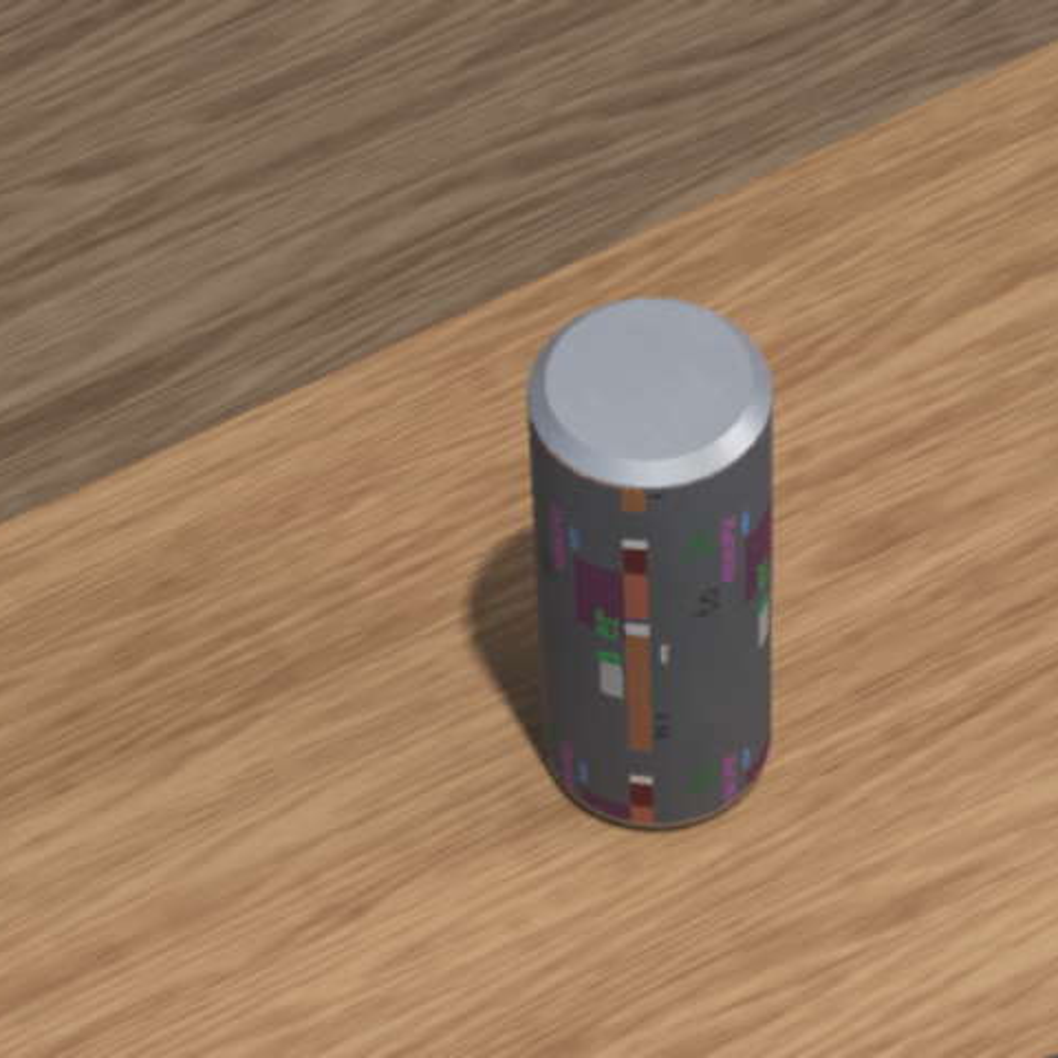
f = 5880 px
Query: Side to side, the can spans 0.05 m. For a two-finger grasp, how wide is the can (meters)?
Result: 0.05 m, as you mentioned.
